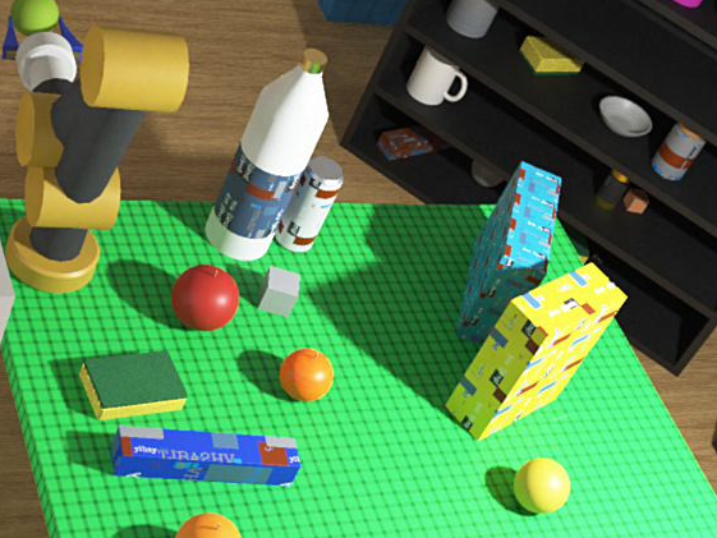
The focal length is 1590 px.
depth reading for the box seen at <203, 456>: 1.78m
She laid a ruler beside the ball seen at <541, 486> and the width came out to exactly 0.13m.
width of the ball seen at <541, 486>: 0.13m
